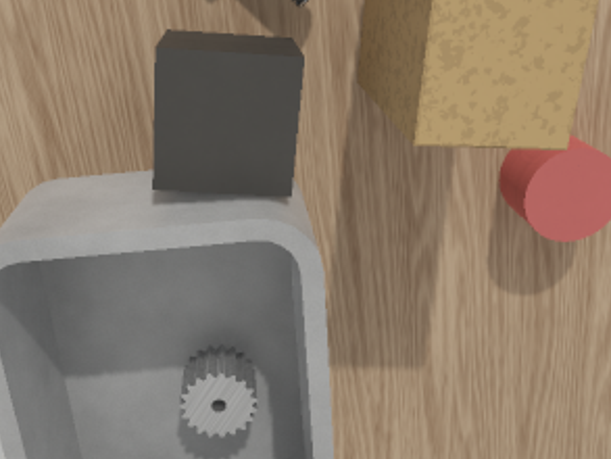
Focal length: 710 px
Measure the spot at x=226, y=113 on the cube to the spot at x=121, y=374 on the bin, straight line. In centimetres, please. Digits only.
15
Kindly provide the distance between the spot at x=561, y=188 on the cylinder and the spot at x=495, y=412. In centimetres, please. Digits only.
12.9
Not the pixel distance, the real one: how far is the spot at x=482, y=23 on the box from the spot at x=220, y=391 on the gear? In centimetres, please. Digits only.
19
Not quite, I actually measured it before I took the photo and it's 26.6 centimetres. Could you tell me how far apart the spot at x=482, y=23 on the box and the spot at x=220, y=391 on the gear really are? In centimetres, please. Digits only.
26.6
